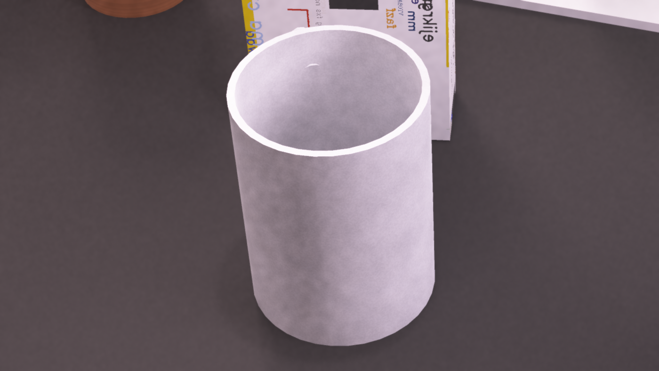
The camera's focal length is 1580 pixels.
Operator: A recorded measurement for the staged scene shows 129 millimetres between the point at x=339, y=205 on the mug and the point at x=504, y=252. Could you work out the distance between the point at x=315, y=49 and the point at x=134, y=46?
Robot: I get 213 millimetres.
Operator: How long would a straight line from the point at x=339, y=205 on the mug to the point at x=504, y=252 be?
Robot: Straight line: 129 millimetres.
